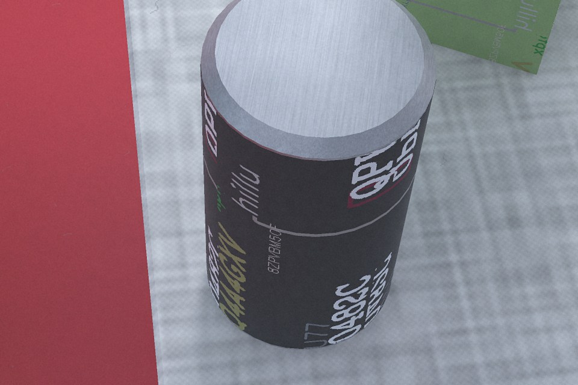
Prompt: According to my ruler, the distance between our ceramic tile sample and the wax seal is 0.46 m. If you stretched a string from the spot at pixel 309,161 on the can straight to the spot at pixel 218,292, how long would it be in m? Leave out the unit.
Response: 0.106

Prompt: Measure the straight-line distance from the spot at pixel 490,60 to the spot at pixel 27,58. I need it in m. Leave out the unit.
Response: 0.982

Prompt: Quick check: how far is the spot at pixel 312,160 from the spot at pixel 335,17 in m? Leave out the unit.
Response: 0.047

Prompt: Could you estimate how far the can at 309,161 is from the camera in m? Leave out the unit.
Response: 0.329

